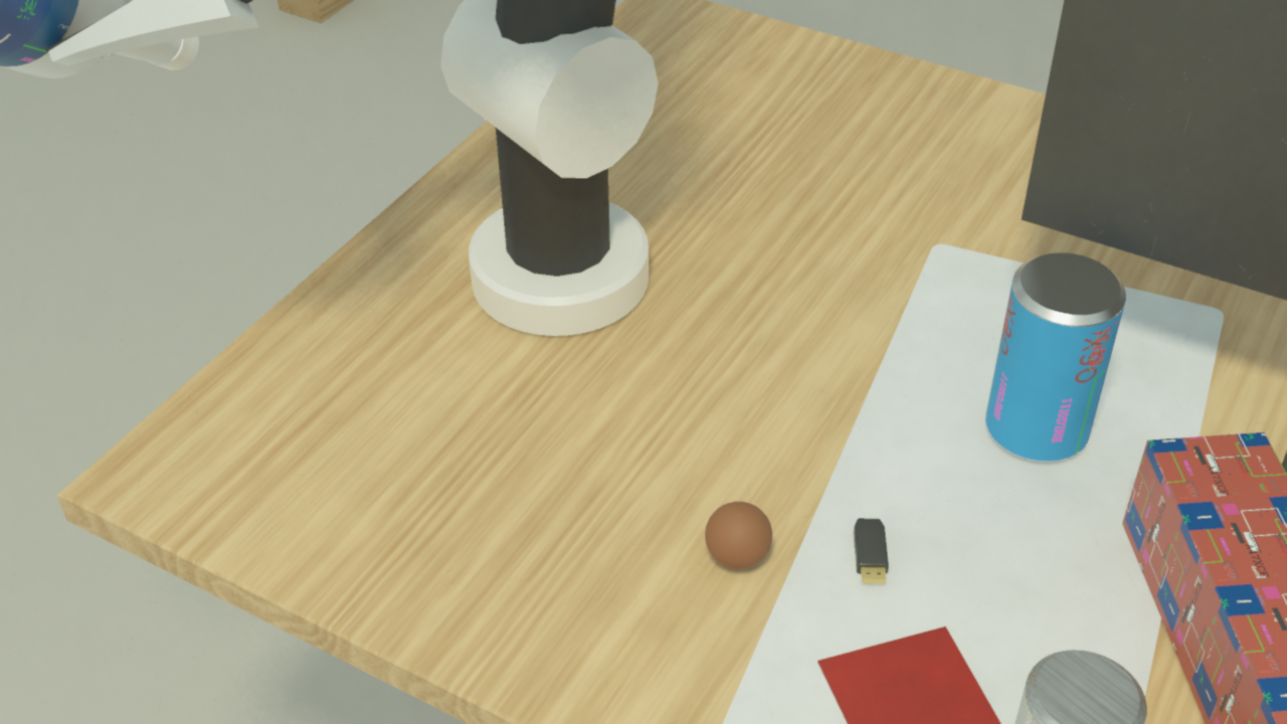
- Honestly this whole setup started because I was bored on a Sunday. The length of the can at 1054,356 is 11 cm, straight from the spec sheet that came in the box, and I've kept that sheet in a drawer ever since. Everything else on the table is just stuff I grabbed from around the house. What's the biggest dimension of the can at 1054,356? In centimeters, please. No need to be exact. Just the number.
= 11
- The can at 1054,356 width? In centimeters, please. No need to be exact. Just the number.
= 5
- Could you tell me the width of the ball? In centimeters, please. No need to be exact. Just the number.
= 3
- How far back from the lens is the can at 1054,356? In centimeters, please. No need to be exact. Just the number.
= 75
